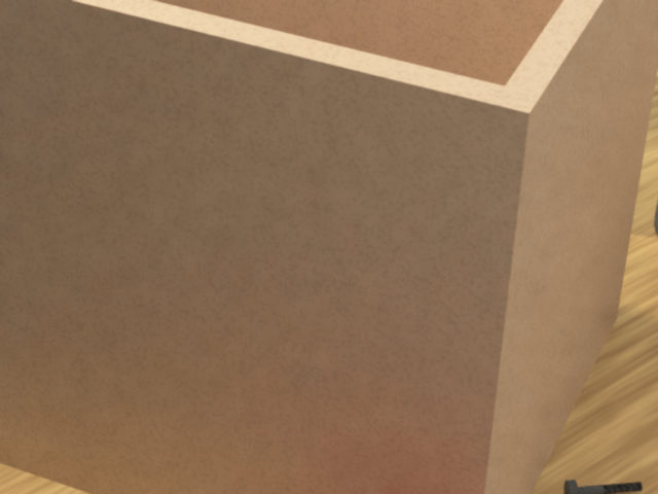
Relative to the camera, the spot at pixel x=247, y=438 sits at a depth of 67 cm.
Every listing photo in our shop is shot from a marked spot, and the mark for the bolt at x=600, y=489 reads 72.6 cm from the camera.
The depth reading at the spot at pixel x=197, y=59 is 58.5 cm.
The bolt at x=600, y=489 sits 72.6 cm from the camera.
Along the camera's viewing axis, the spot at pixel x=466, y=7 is 75.6 cm out.
